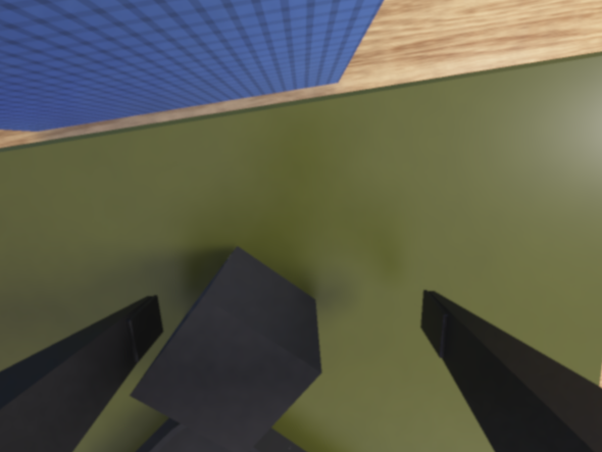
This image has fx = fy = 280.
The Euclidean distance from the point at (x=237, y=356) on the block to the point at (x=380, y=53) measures 40.5 inches.
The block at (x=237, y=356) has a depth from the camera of 3.5 inches.
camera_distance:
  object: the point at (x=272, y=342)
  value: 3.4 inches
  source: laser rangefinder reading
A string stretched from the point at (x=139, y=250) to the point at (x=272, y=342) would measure 3.1 inches.
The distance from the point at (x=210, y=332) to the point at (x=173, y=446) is 4.4 inches.
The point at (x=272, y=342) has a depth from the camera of 3.4 inches.
